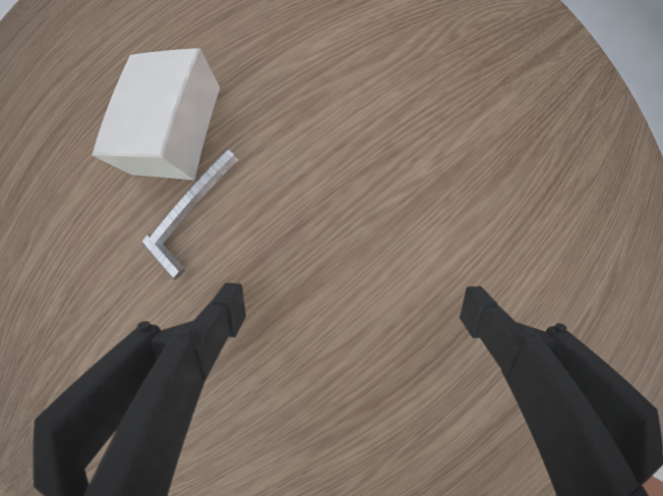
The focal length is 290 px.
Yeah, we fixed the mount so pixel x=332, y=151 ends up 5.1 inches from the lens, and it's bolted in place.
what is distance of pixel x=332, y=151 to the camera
5.1 inches

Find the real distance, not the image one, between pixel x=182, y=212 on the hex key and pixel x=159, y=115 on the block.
~1.8 inches

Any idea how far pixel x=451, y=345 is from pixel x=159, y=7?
~10.9 inches

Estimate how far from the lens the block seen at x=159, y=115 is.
~3.5 inches

